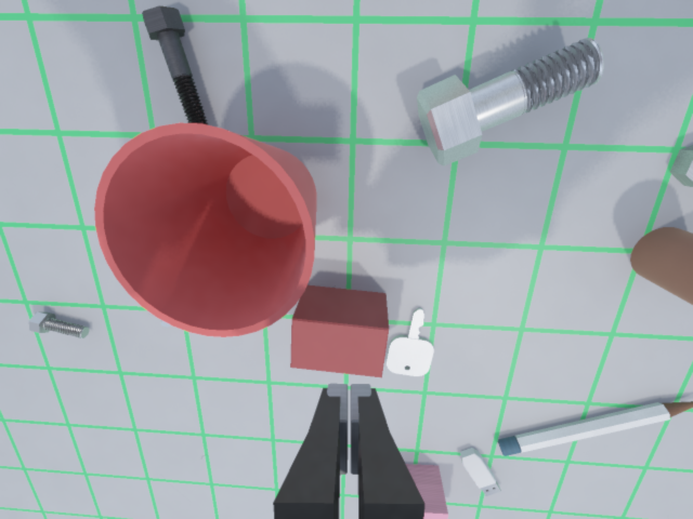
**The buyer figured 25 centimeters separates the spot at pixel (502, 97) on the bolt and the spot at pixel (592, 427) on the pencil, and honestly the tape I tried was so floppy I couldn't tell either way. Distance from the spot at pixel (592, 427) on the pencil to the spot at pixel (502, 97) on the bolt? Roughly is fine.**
The distance is about 22 centimeters.

